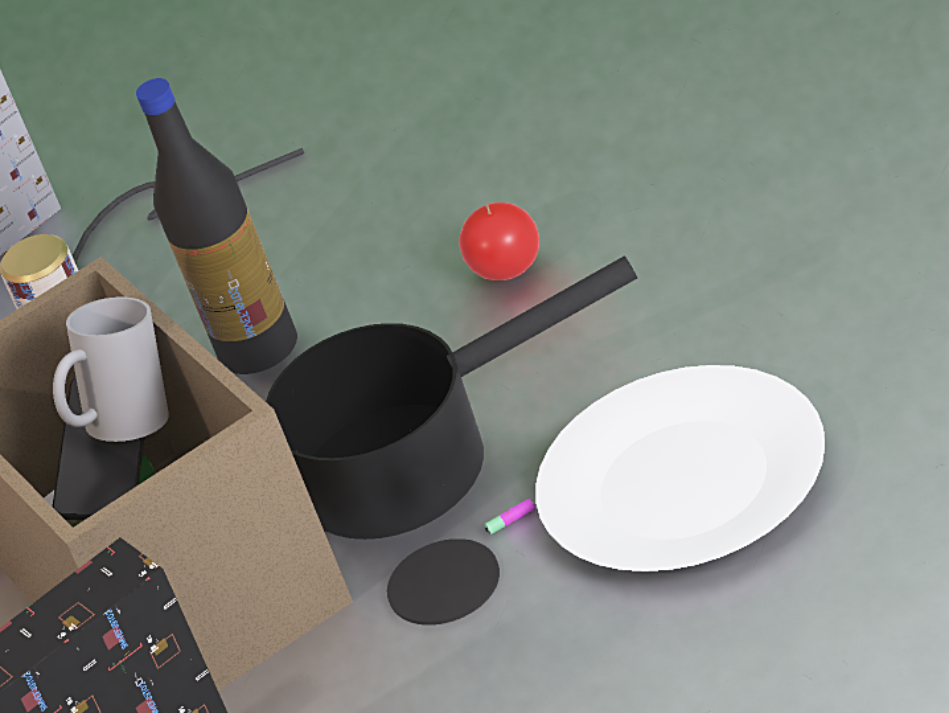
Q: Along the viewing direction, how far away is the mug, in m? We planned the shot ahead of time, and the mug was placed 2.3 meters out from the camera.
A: 2.3 meters
